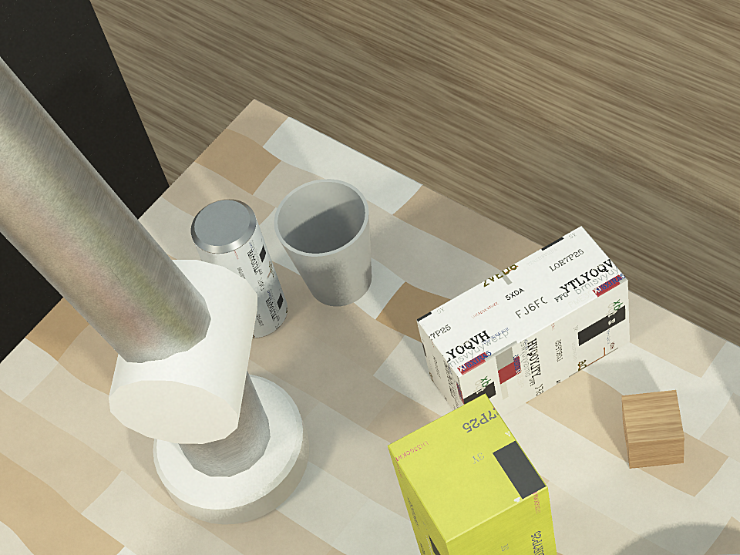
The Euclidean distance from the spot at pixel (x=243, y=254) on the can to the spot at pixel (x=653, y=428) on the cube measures 34 cm.
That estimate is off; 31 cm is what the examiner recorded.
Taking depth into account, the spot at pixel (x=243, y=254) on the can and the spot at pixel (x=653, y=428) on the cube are 31 cm apart.
